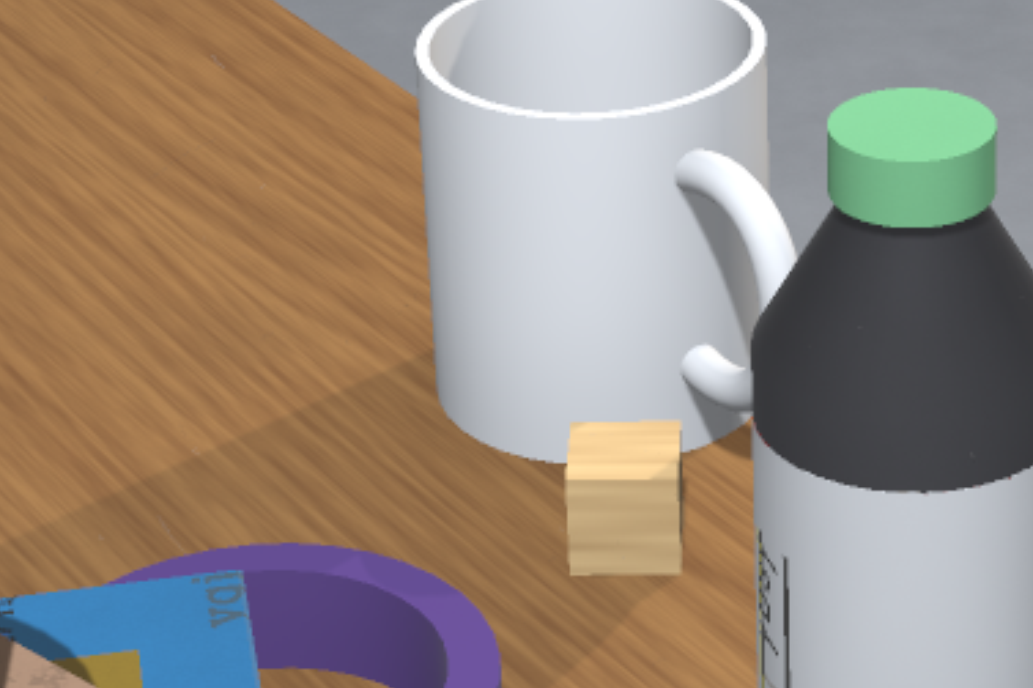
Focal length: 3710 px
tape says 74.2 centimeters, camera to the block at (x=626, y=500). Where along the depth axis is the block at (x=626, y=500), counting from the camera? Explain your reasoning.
Distance from the camera = 74.2 cm (given)
So the depth is 74.2 cm.
